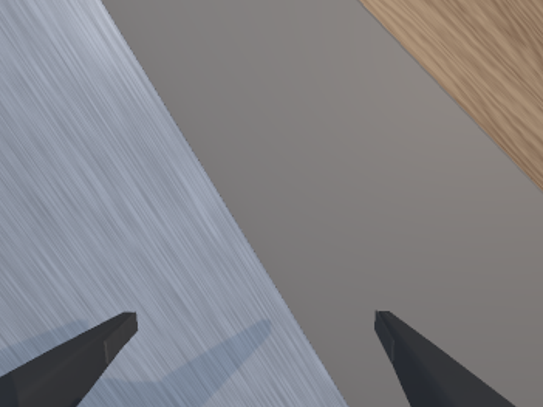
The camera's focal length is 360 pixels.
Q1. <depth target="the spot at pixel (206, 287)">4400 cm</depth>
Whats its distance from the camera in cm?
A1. That 4400 cm doesn't fit this picture. I'd estimate 22 cm.

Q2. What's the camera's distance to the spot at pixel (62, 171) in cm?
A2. 21.4 cm.

